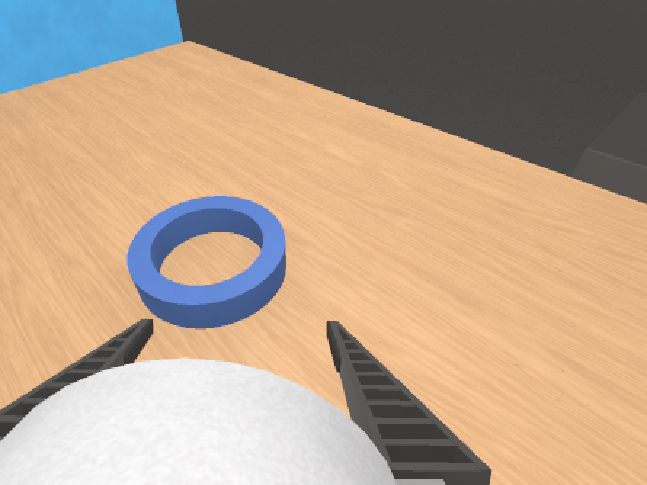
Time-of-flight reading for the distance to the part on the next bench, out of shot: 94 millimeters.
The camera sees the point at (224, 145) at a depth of 399 millimeters.
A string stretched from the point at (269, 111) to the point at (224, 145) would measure 91 millimeters.
